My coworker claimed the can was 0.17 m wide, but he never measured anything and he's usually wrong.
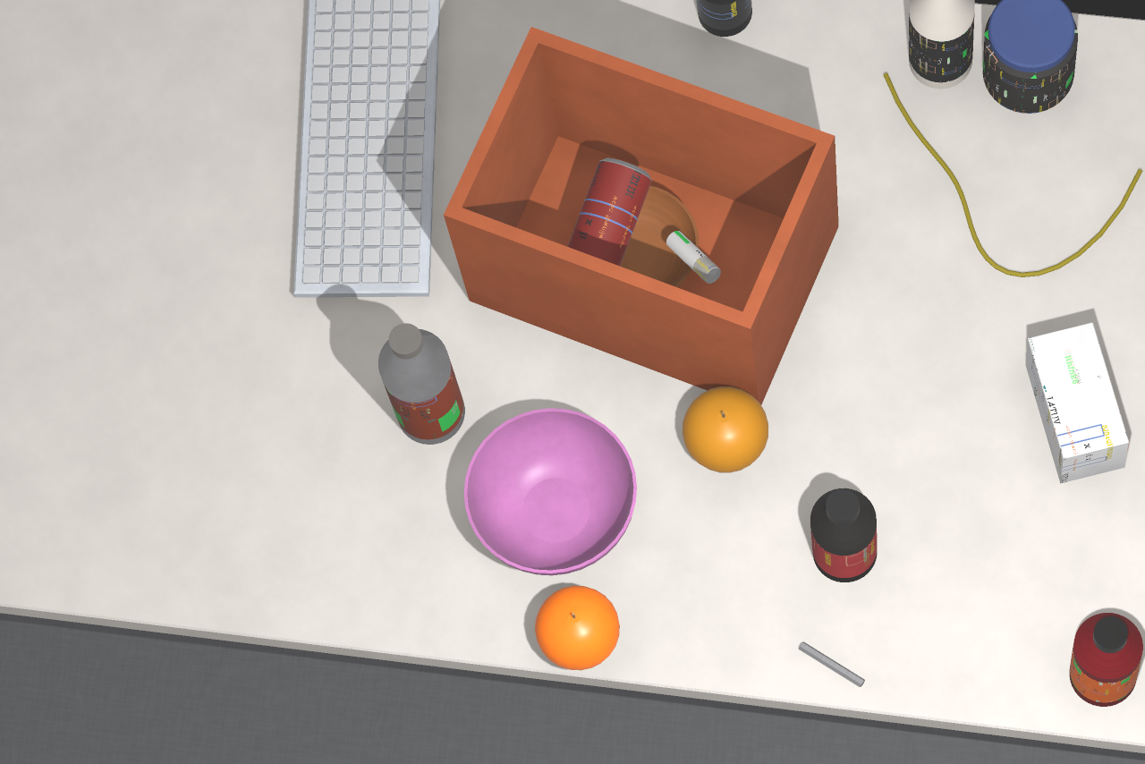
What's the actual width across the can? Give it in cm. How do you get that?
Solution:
Depth ~ 360.1 cm
Edges: (585, 200), (637, 219)
Size in pixels = sqrt((637 - 585)**2 + (219 - 200)**2) = 55 px
Focal length ~ 3840 px
Real size = depth * size in pixels / focal length = 360.1 * 55 / 3840 = 5.2 cm
